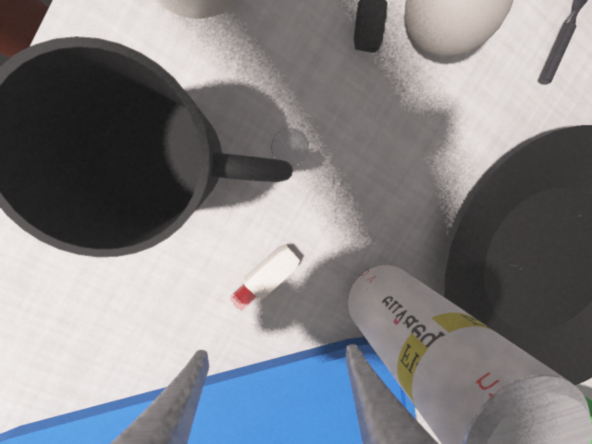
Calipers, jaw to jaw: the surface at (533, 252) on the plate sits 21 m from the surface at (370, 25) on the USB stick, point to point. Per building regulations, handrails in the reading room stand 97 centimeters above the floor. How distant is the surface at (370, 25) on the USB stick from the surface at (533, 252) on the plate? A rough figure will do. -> Roughly 21 centimeters. The 21 m figure must have the wrong number or unit.
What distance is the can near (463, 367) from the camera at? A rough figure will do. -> 13 centimeters
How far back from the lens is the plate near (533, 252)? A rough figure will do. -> 26 centimeters
